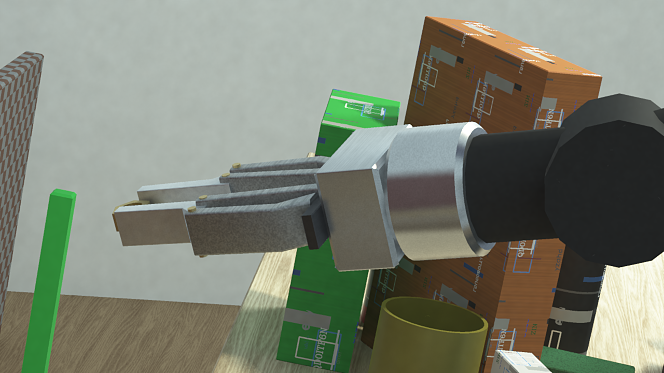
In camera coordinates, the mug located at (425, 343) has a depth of 158 centimeters.
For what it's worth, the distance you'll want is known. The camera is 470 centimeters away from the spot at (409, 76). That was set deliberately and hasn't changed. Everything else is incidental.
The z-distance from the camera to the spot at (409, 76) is 470 centimeters.
